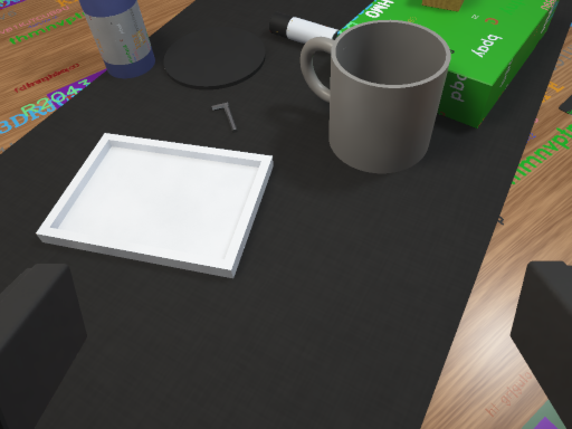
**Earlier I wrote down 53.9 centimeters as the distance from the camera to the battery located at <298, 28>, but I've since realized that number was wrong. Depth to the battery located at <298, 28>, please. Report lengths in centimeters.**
45.4

